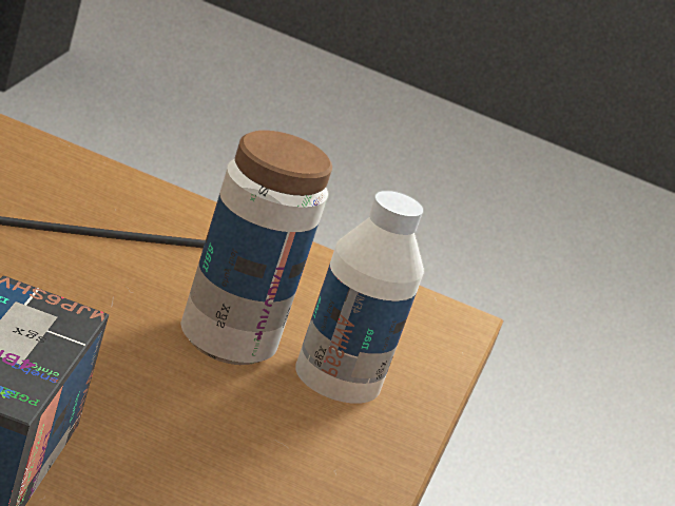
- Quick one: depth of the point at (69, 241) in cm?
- The point at (69, 241) sits about 116.7 cm away.
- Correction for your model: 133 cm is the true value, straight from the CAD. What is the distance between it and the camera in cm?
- From what you told me, 133 cm.
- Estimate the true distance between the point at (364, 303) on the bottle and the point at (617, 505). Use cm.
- I get 157.7 cm.
